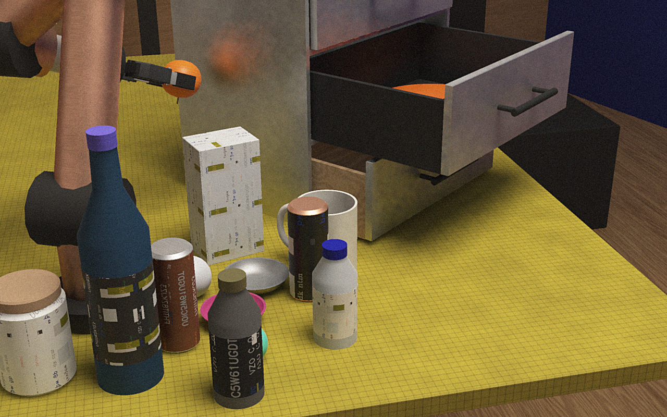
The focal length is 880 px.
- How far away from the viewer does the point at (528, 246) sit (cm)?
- 131.3 cm.
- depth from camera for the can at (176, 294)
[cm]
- 102.5 cm.
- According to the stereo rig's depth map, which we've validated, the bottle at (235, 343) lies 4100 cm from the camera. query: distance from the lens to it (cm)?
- Roughly 92.8 cm. The 4100 cm figure must have the wrong number or unit.
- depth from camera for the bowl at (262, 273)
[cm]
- 123.2 cm.
